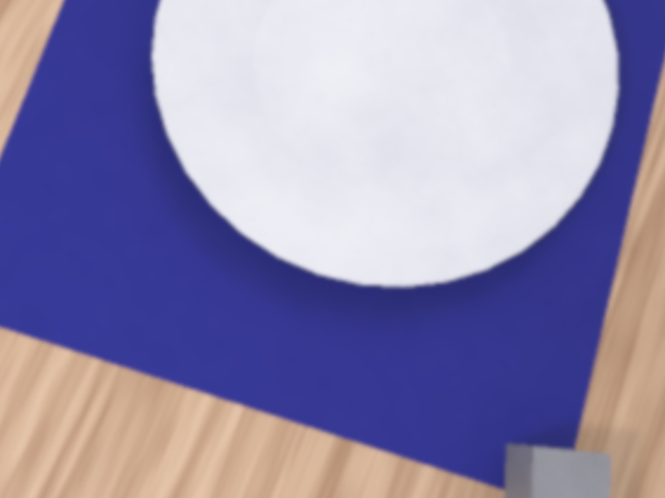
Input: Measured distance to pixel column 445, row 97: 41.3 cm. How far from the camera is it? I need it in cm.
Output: 41.3 cm
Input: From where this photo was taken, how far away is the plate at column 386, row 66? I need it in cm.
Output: approx. 41.3 cm
